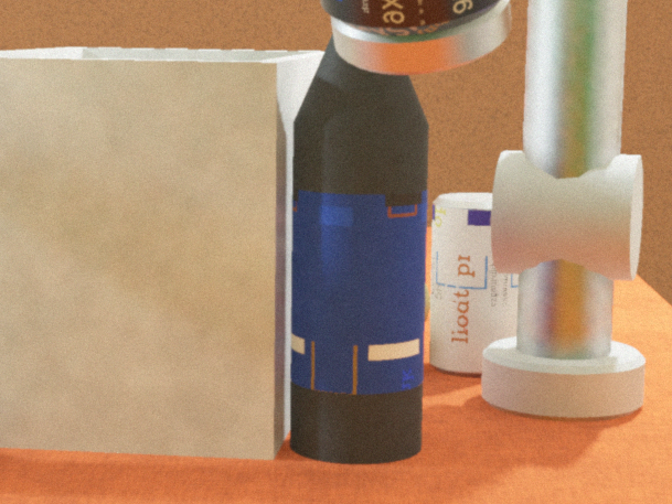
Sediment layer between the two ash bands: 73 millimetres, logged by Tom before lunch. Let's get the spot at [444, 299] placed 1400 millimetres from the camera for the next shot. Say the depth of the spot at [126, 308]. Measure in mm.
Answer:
863 millimetres
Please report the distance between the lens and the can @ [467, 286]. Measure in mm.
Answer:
1060 millimetres
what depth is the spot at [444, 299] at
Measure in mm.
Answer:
1071 millimetres
